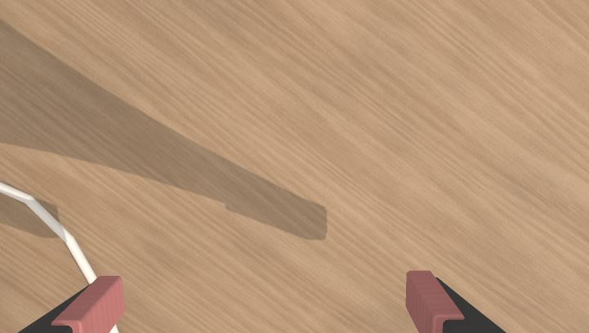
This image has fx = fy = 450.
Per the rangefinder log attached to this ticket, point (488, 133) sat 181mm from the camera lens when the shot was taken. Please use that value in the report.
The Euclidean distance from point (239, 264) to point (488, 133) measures 115mm.
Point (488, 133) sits 181mm from the camera.
